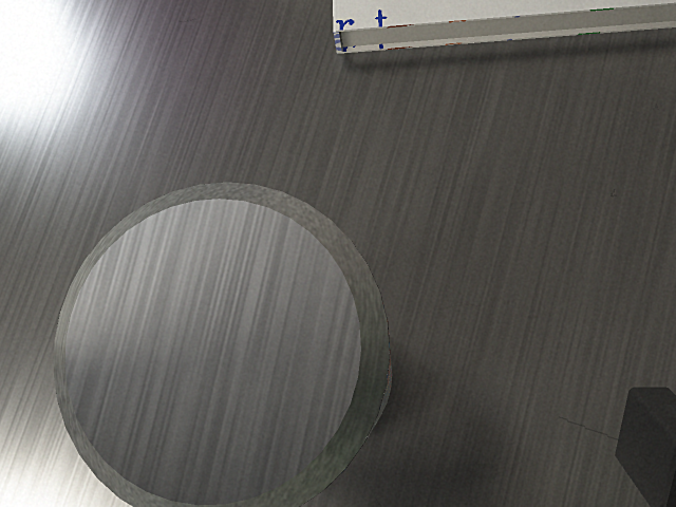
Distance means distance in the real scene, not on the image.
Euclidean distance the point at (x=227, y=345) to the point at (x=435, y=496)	14.5 cm
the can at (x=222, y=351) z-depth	9.6 cm
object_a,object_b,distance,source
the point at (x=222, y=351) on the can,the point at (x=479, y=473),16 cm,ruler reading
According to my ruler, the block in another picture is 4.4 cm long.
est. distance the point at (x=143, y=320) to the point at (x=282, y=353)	2.4 cm
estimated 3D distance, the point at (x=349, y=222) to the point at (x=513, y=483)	11.2 cm
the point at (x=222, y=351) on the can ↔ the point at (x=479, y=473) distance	16 cm
